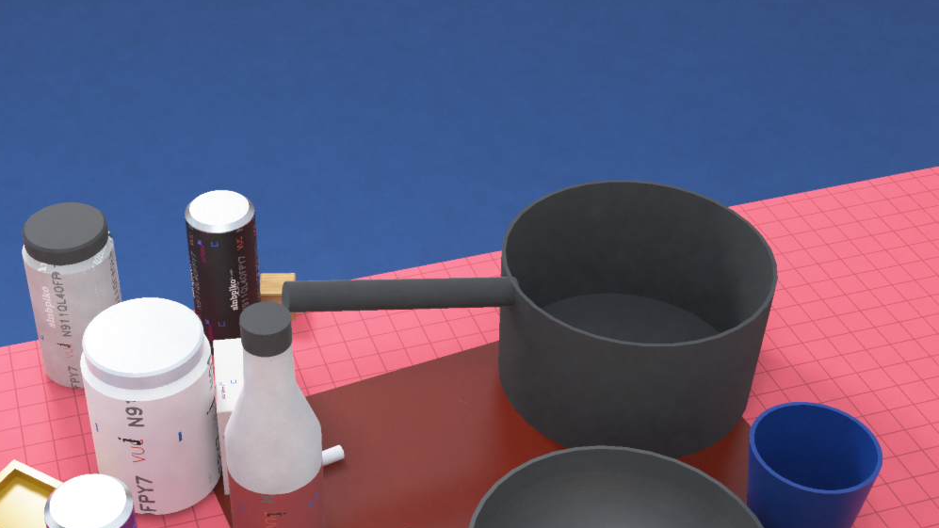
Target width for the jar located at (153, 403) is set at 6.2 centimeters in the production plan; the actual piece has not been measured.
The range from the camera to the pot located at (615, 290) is 120.1 centimeters.
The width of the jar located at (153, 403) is 8.6 centimeters.
